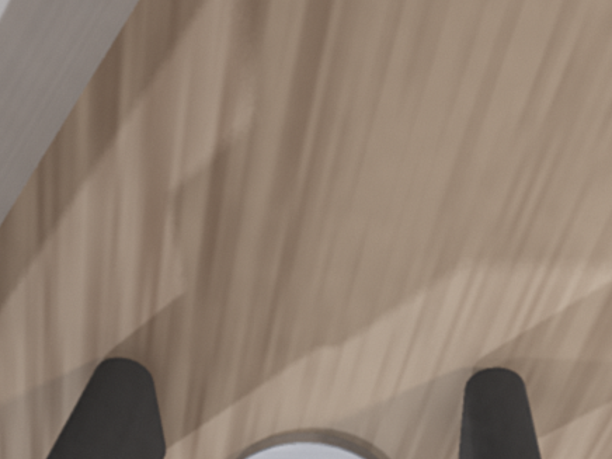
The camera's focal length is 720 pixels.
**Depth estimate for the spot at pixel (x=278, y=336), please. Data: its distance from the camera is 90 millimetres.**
90 millimetres

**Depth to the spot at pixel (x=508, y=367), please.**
approximately 89 millimetres

